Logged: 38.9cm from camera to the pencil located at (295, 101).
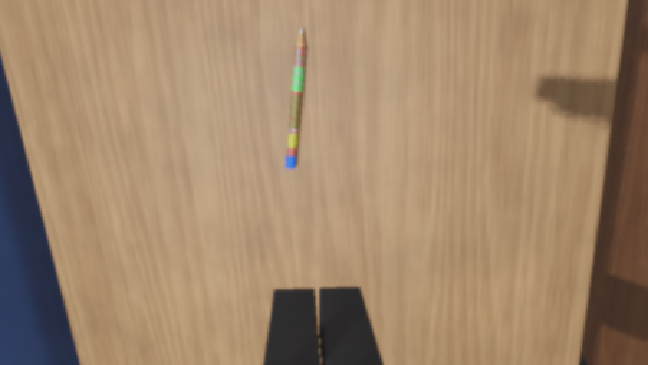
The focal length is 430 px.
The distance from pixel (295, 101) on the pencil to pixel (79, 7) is 24.1cm.
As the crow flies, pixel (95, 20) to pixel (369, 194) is 32cm.
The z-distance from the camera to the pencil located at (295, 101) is 38.9cm.
